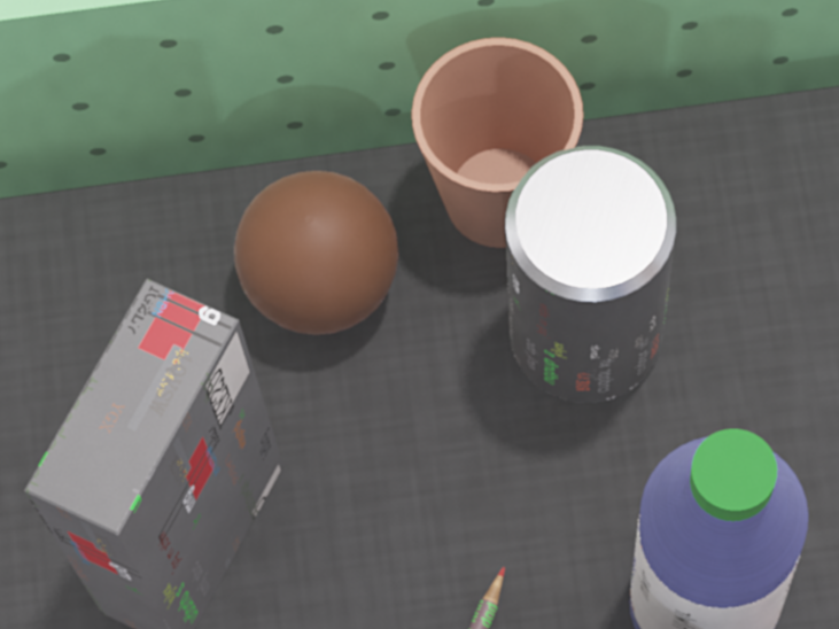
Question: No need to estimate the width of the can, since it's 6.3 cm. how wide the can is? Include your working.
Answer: True span ≈ 6.3 cm, as given
So the width is 6.3 cm.
